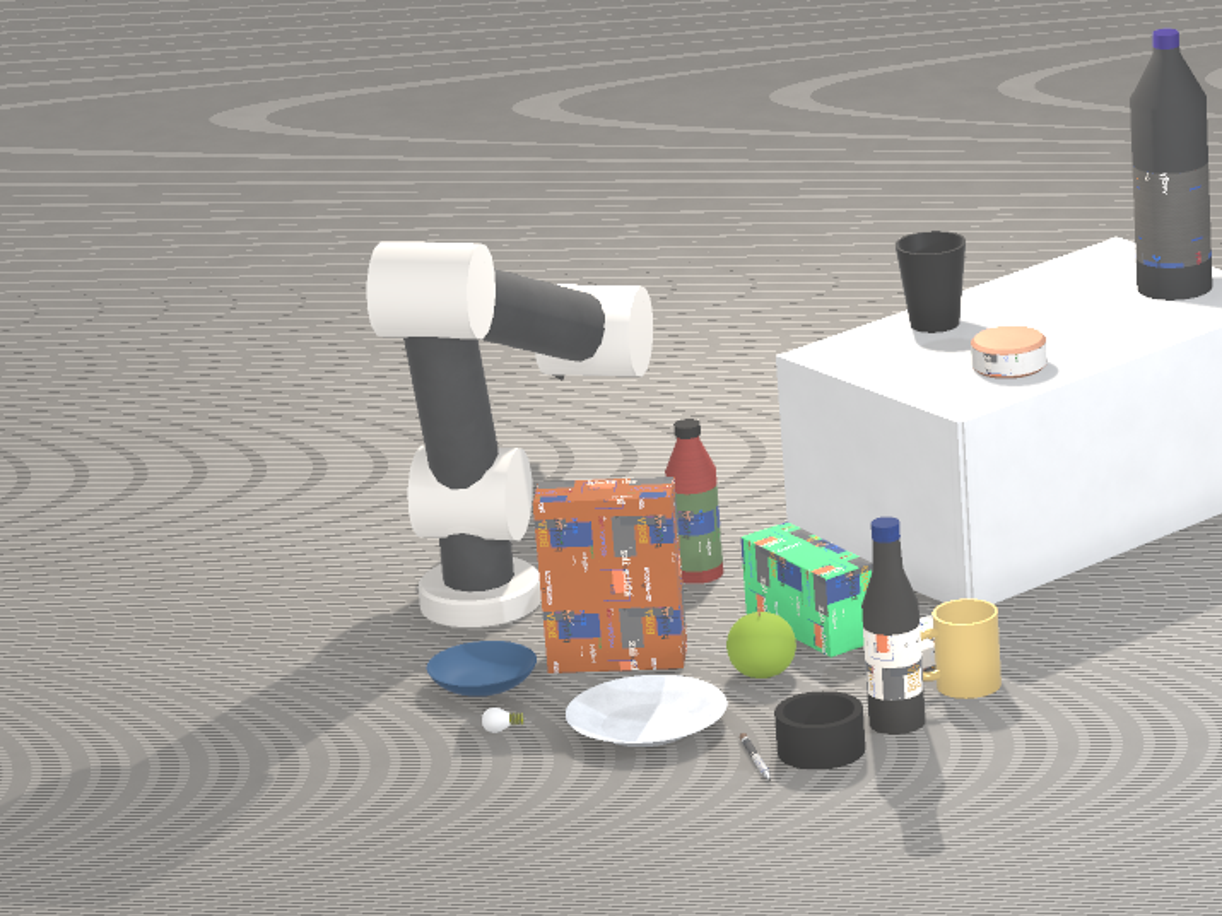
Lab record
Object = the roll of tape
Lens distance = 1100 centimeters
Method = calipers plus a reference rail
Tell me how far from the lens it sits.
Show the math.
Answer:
Distance from the camera ≈ 1100.0 cm (as stated)
There's nothing to calculate: the depth is 1100.0 cm.
